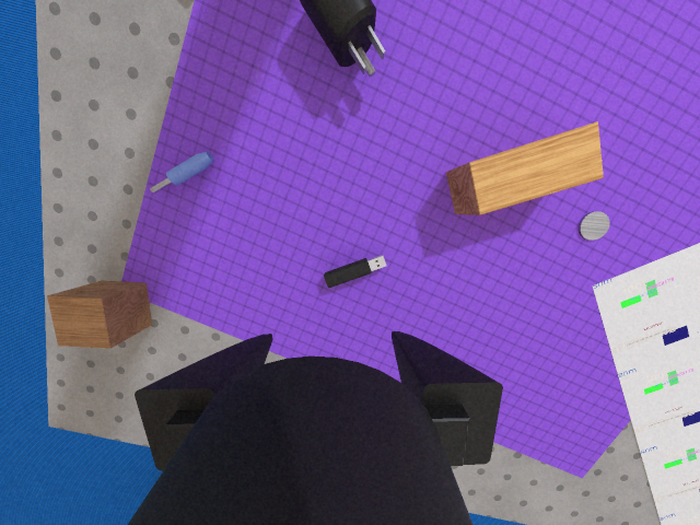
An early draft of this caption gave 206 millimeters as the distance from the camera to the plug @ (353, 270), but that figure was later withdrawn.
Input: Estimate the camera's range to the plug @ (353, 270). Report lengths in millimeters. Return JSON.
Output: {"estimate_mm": 175}
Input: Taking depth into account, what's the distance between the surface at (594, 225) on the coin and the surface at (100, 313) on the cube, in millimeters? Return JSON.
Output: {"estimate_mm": 342}
